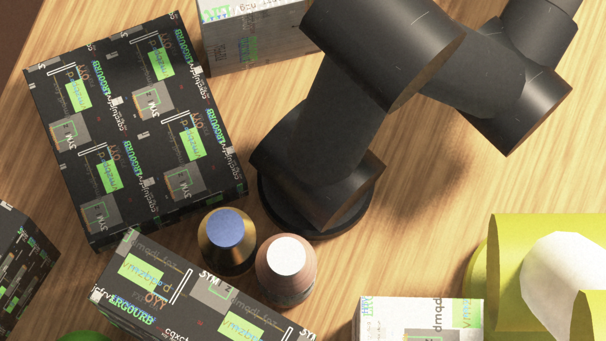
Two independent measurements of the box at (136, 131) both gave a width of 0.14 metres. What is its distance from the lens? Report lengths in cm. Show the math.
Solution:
Real size: about 14.0 cm (as stated)
Edges: (57, 162), (215, 100)
Apparent size = sqrt((215 - 57)^2 + (162 - 100)^2) = 170 px
Focal length: about 1790 px
Depth = focal length * real size / apparent size = 1790 * 14.0 / 170 = 147.4 cm
